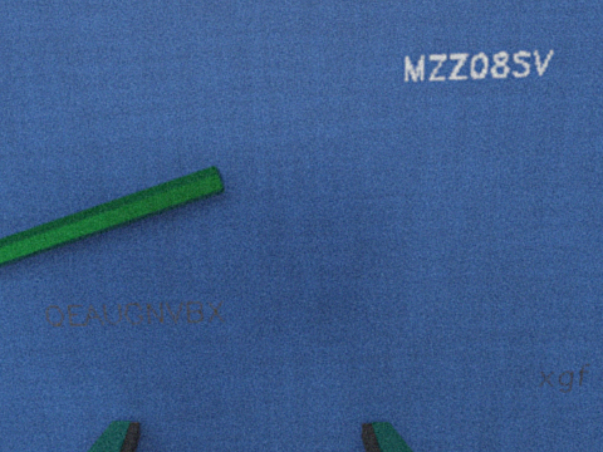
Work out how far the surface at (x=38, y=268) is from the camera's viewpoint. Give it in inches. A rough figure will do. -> Roughly 5 inches.
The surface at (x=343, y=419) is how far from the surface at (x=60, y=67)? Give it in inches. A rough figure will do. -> Roughly 4 inches.
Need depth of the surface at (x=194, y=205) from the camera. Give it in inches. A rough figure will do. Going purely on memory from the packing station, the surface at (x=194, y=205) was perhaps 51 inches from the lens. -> Roughly 5 inches.
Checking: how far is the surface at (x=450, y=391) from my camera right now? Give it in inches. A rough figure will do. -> Roughly 6 inches.
